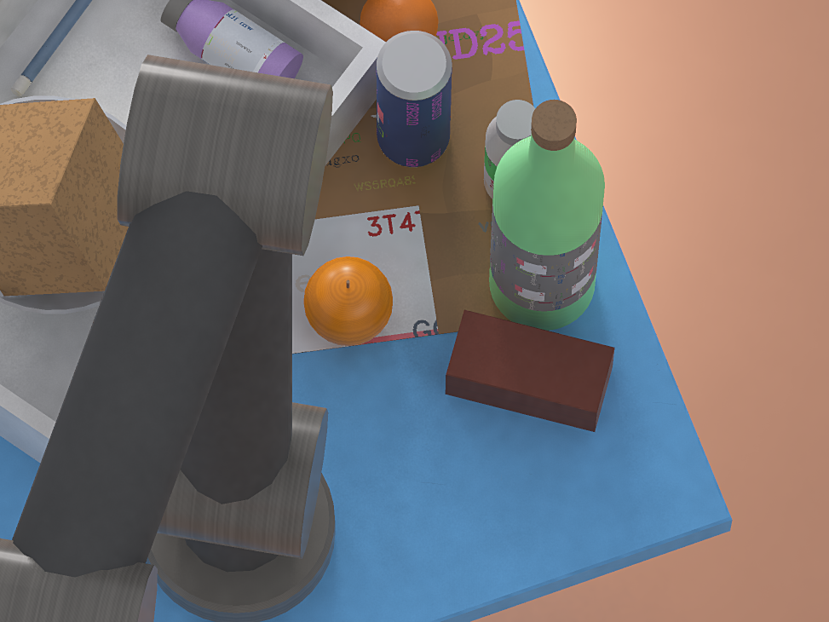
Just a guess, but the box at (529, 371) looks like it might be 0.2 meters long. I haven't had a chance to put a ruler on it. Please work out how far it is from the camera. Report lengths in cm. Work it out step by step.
True size ≈ 11.1 cm
Endpoints: (452, 351), (605, 390)
Apparent size = √((605 − 452)² + (390 − 351)²) = 158 px
Focal length ≈ 5360 px
Depth = focal length × true size ÷ apparent size = 5360 × 11.1 ÷ 158 = 376.6 cm
